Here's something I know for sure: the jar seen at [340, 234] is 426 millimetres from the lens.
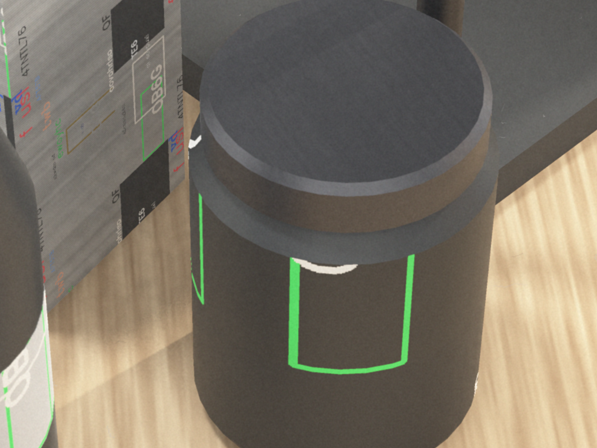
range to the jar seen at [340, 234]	426 millimetres
